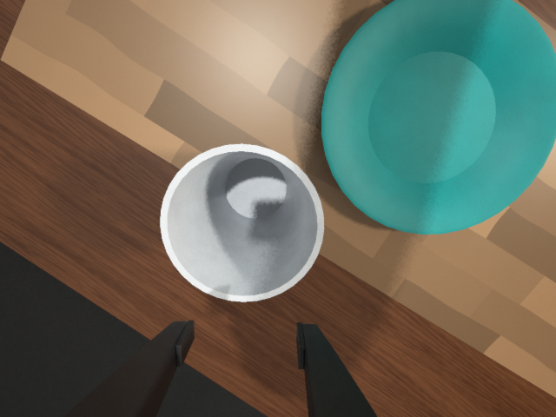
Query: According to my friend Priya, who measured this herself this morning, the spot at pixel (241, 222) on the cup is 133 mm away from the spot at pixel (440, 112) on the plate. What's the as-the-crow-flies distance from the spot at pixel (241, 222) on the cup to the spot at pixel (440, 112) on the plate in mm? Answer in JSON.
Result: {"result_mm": 133}
